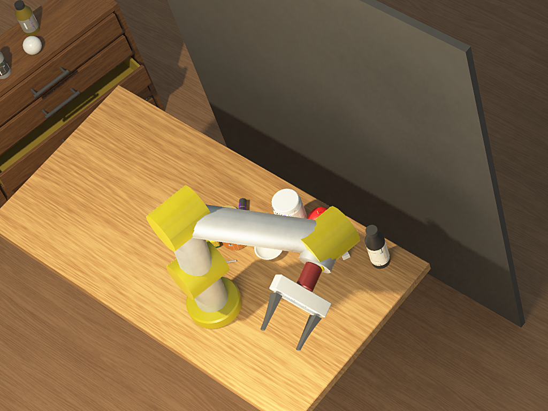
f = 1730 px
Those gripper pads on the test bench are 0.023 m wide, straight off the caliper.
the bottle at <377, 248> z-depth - 4.3 m
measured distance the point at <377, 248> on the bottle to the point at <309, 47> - 0.6 m
